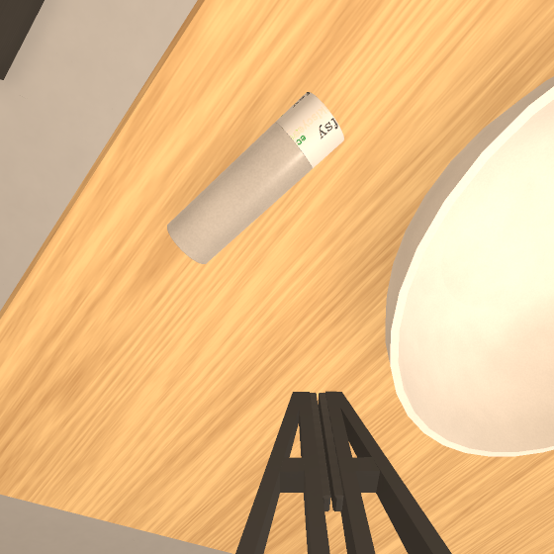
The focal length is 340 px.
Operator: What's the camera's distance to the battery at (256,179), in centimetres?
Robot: 11.6
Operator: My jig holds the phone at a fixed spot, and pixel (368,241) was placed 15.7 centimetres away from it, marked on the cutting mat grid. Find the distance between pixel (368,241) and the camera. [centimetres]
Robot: 15.7
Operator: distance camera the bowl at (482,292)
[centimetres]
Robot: 17.6
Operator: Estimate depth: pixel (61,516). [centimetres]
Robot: 135.4
